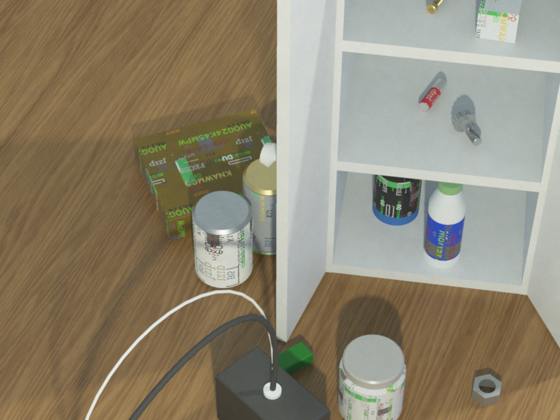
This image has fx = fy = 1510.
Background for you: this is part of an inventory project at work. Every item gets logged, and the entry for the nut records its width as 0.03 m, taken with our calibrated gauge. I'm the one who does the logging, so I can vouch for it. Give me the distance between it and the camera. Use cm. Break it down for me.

Real size = 3.0 cm (your figure)
Edges: (473, 387), (499, 392)
Size in pixels = sqrt((499 - 473)**2 + (392 - 387)**2) = 26 px
Depth = focal length * real size / size in pixels = 1510 * 3.0 / 26 = 174.2 cm
